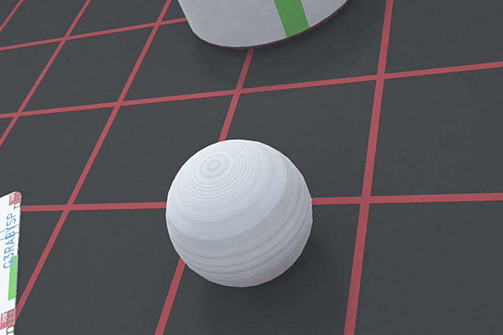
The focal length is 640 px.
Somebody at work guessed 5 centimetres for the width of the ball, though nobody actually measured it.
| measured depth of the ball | 17 centimetres. |
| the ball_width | 4 centimetres. |
